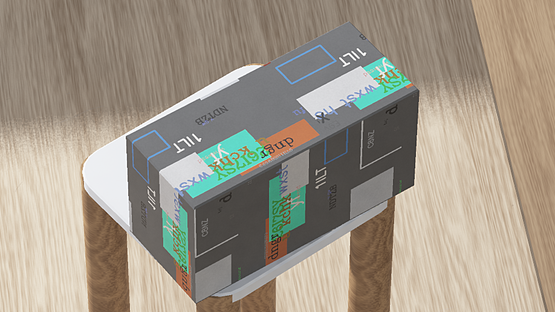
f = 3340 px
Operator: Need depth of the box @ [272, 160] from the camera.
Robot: Approx. 1.5 m.
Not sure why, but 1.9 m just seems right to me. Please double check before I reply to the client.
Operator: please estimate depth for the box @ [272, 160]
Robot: Approx. 1.5 m.
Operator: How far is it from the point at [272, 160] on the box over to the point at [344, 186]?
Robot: Approx. 0.06 m.
